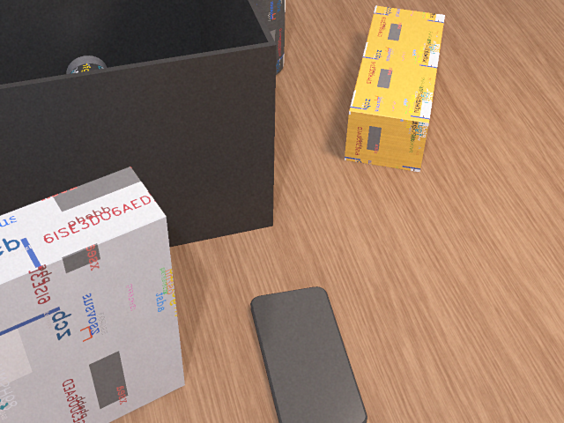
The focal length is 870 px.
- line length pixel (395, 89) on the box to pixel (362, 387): 33.3 centimeters
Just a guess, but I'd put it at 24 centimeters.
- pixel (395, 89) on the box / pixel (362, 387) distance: 33.3 centimeters
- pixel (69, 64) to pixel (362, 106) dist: 36 centimeters
